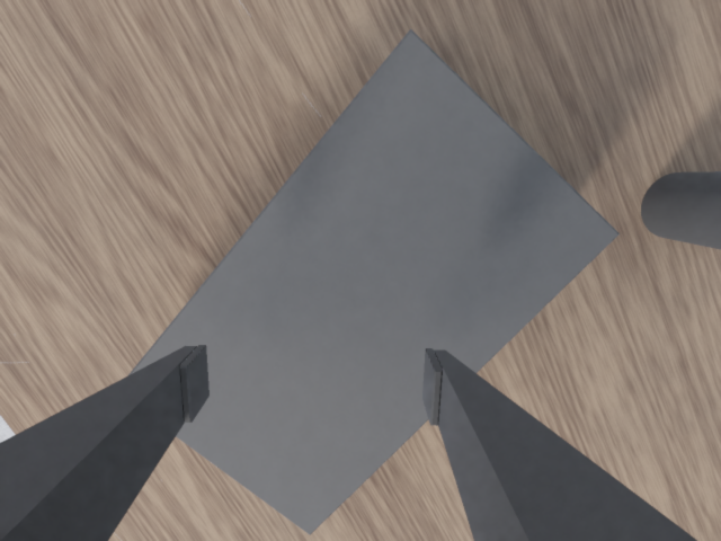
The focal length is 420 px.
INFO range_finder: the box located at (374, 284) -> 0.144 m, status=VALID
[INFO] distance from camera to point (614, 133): 0.175 m
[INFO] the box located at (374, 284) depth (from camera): 0.144 m
